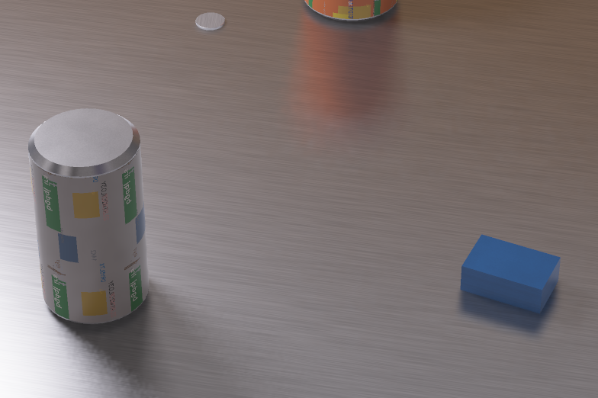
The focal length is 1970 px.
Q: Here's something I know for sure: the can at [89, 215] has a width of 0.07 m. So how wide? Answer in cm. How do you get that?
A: Actual size ≈ 7.0 cm (your figure)
Answer: 7.0 cm
